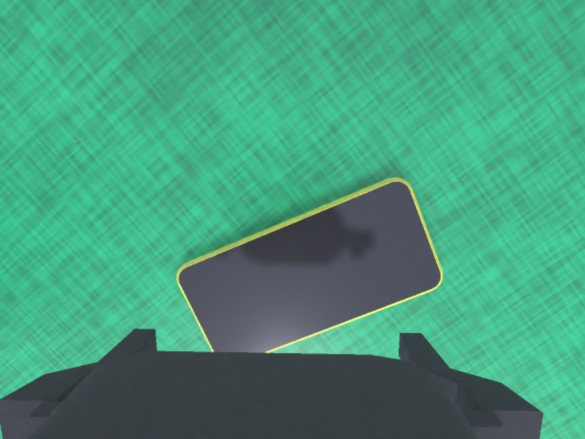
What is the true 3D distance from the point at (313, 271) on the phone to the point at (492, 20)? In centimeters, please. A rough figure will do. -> approximately 17 centimeters
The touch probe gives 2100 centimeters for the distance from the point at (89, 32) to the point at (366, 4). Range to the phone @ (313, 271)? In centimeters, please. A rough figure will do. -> approximately 22 centimeters
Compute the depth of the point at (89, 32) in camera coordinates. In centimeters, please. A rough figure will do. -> approximately 21 centimeters
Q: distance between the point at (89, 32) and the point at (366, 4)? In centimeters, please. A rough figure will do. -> About 16 centimeters, going by the photo. Is 2100 centimeters a typo?
